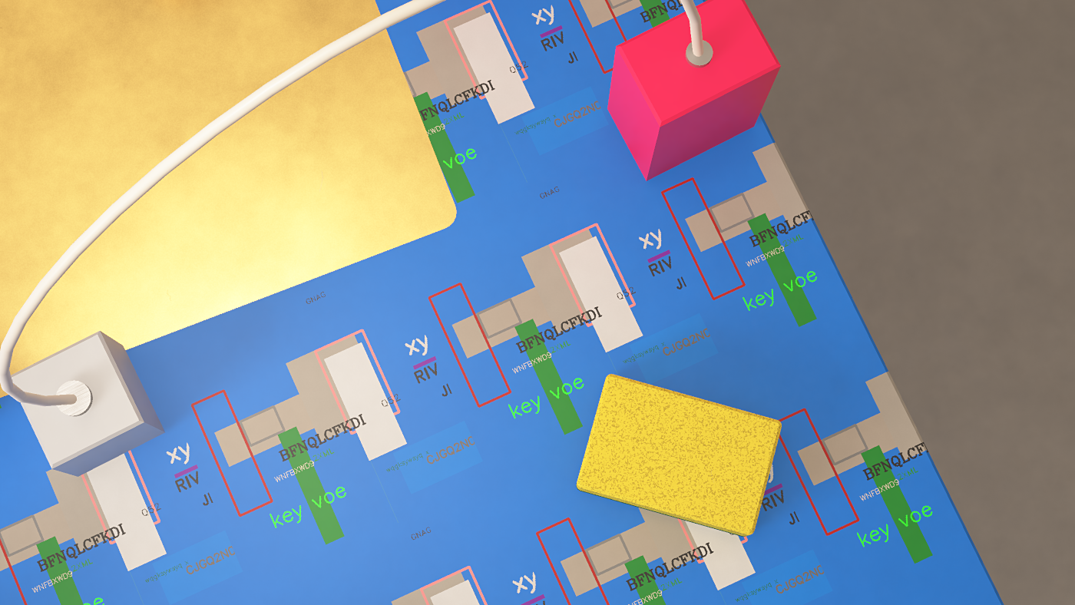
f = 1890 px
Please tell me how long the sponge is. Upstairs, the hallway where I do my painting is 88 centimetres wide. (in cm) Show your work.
Distance ≈ 115.0 cm
Endpoints: (591, 431), (767, 480)
Apparent span = √((767 − 591)² + (480 − 431)²) = 183 px
Real span = distance × apparent span ÷ focal length = 115.0 × 183 ÷ 1890 = 11.1 cm
